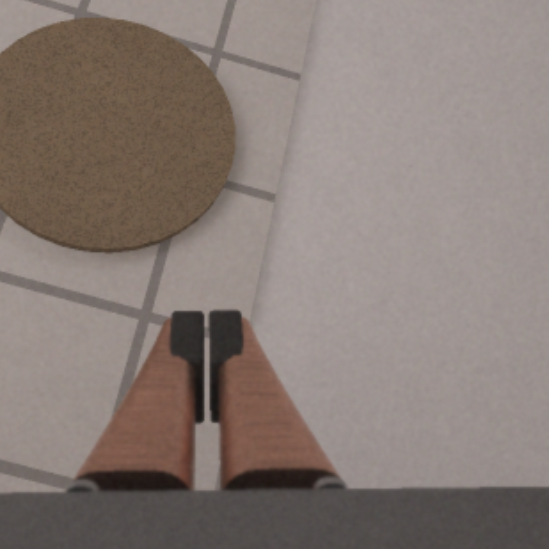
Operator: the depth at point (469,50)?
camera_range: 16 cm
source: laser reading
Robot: 16 cm
